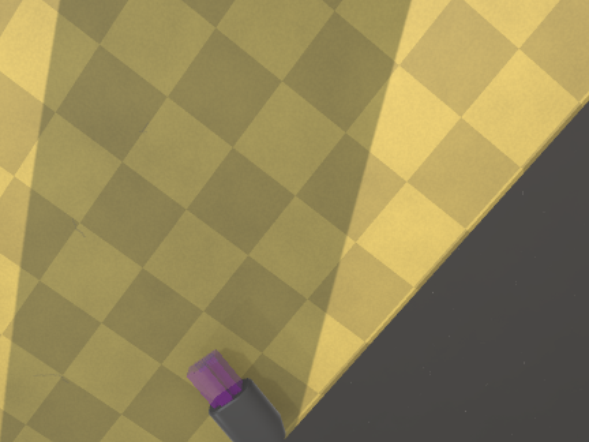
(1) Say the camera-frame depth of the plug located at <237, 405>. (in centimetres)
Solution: 19.9 cm.
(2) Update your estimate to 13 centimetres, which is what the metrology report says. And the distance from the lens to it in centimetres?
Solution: 13 cm.
